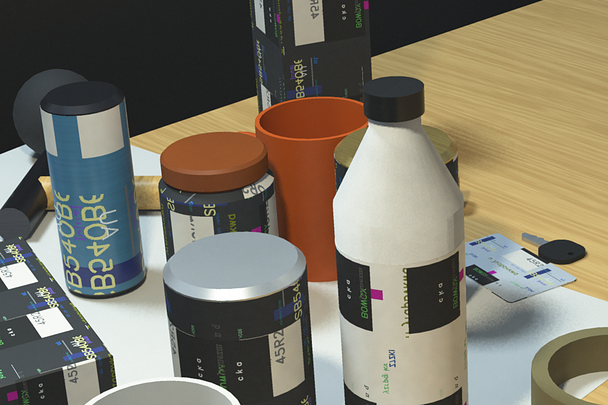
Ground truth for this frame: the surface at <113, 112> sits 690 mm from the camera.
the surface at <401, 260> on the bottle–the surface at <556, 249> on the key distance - 211 mm
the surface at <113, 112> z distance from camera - 690 mm
